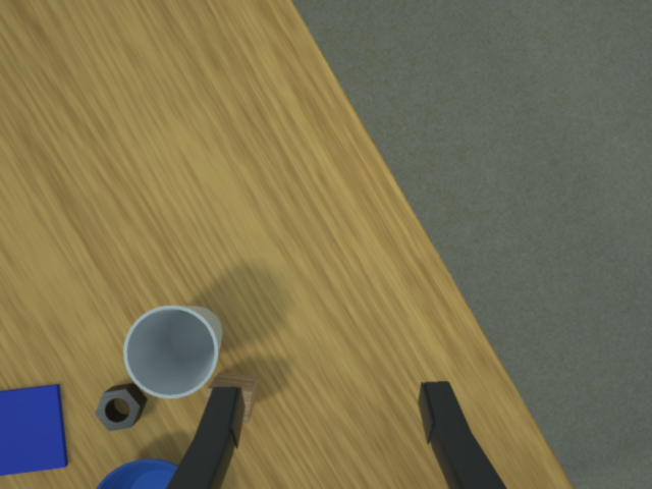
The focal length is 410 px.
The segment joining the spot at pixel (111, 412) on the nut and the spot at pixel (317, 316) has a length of 22.9 centimeters.
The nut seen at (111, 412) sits 41.2 centimeters from the camera.
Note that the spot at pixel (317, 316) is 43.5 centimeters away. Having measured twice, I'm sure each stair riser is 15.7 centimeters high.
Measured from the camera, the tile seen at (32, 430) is 41.6 centimeters away.
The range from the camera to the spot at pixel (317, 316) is 43.5 centimeters.
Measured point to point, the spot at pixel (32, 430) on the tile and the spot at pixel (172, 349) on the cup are 16.4 centimeters apart.
